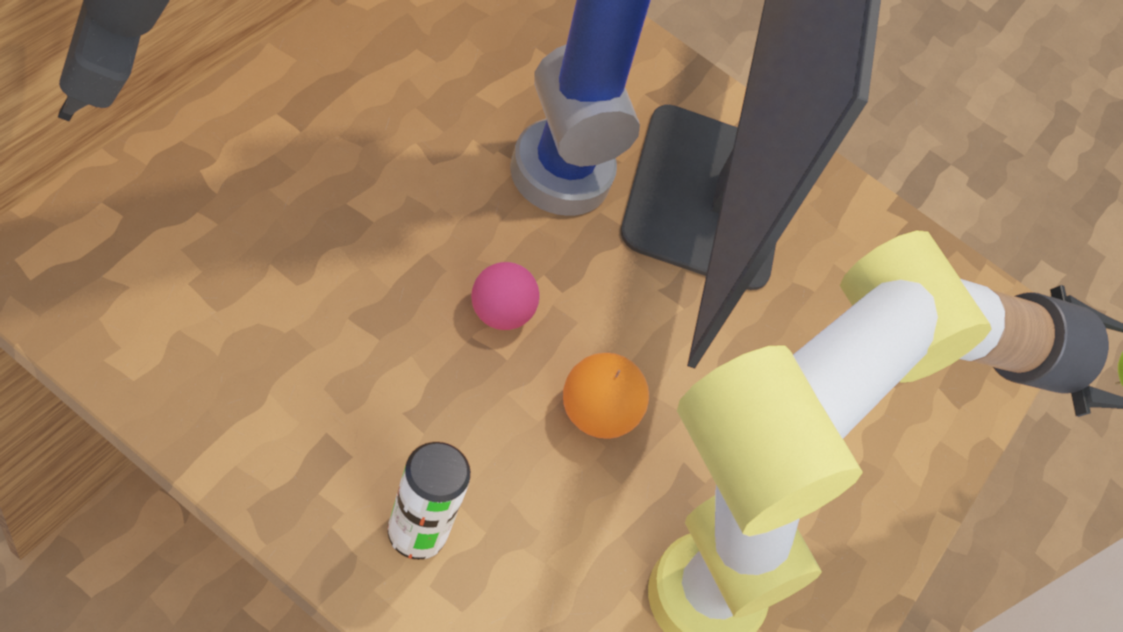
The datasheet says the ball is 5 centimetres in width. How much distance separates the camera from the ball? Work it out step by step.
Actual size: about 5.0 cm (your figure)
Edge pixels: (471, 295), (539, 295)
Size in the image = 539 - 471 = 68 px
Focal length: about 1230 px
Distance from the camera = focal length * actual size / size in the image = 1230 * 5.0 / 68 = 90.4 cm
